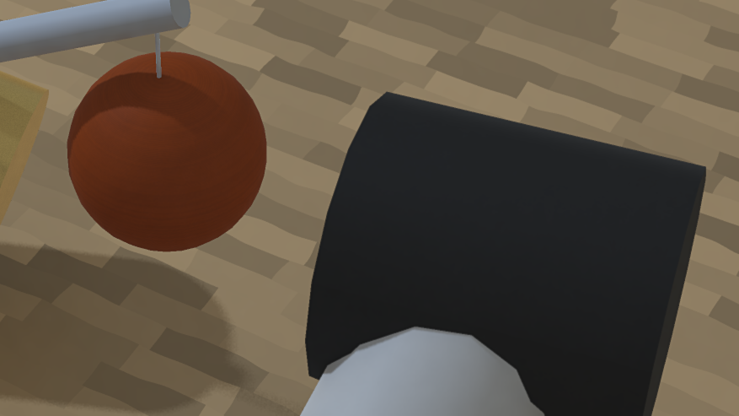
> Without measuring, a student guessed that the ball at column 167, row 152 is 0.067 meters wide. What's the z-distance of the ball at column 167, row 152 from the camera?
0.614 meters.
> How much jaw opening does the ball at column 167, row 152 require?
0.065 meters.
